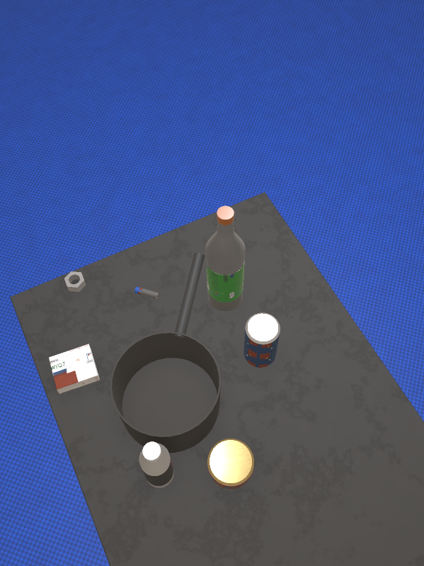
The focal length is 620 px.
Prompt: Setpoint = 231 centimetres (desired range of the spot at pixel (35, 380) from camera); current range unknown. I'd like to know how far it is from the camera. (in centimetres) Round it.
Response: 203 centimetres.

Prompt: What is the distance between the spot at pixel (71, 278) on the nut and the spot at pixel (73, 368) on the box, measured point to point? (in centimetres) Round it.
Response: 22 centimetres.

